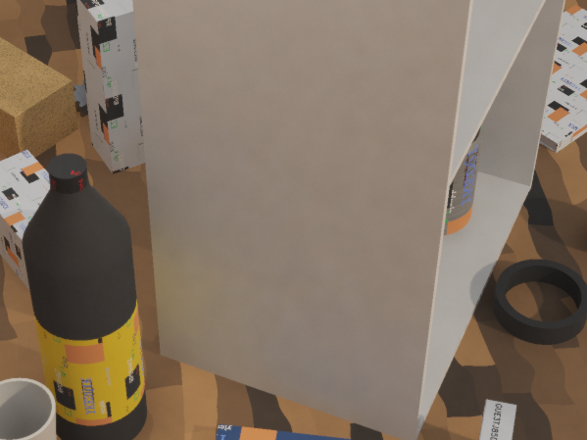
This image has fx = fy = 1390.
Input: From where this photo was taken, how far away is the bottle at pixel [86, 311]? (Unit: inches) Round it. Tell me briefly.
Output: The camera is separated from the bottle at pixel [86, 311] by 45 inches.
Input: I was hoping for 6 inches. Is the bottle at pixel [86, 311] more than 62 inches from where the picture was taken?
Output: Nope
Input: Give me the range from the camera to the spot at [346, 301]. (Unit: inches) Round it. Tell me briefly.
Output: Seen from the camera, the spot at [346, 301] lies at a depth of 47 inches.
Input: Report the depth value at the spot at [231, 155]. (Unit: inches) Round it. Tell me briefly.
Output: The spot at [231, 155] has a depth from the camera of 44 inches.
